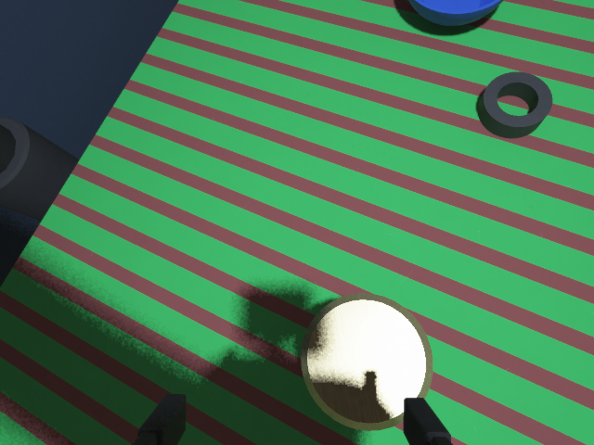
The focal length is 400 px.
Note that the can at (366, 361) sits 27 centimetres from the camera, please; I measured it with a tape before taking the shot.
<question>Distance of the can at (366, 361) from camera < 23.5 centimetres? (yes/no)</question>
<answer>No.</answer>
